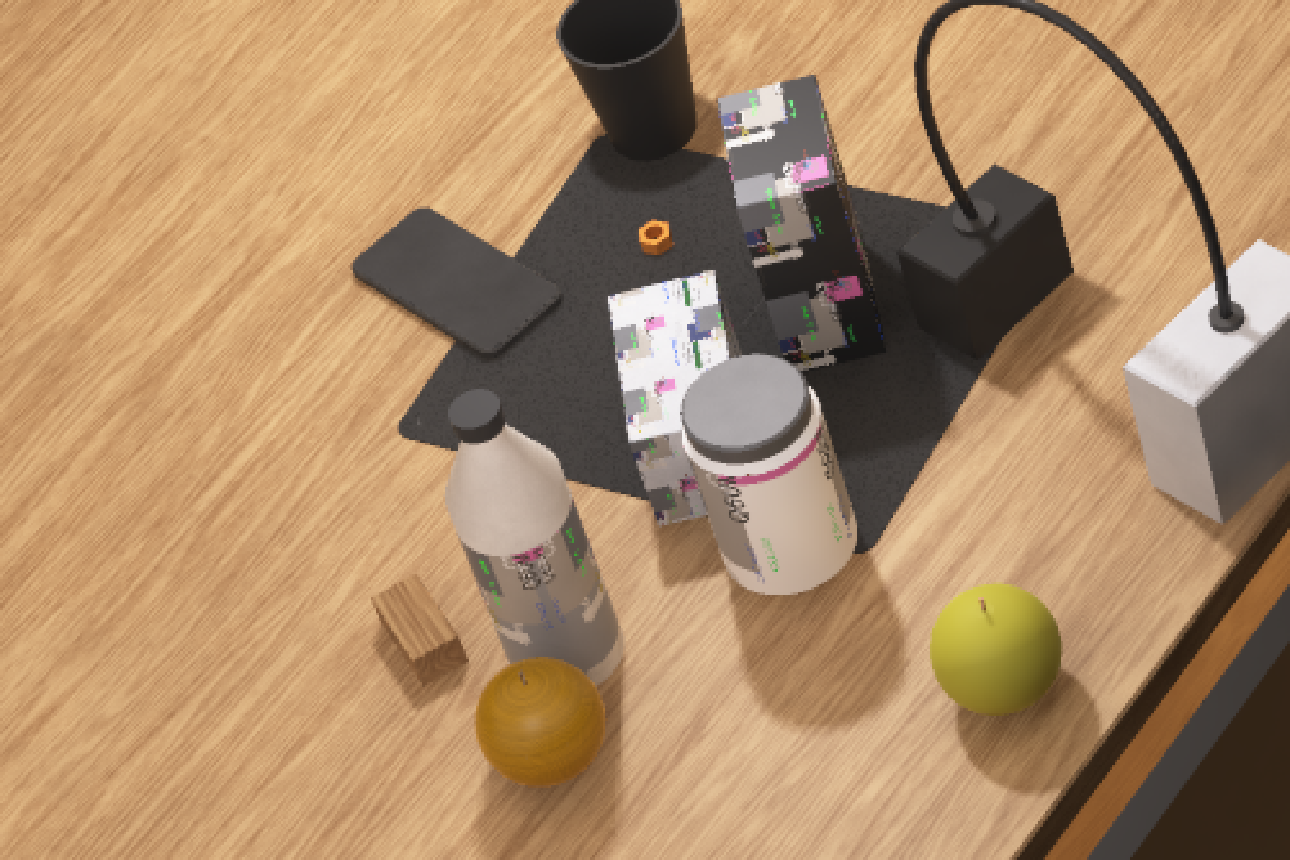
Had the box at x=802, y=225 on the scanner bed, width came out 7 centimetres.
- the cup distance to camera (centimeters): 347
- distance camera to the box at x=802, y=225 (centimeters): 329
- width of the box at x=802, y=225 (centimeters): 7
